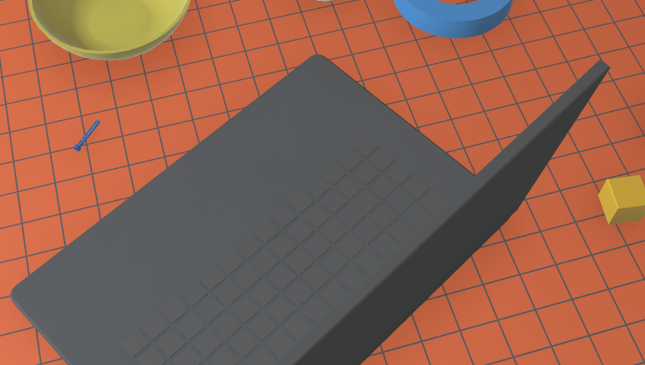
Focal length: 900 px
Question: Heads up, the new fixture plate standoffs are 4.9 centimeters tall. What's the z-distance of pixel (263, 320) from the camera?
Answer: 67.3 centimeters from the camera.

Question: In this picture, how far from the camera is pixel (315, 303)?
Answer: About 68 centimeters.

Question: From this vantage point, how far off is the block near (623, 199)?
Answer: It's about 71.1 centimeters away.

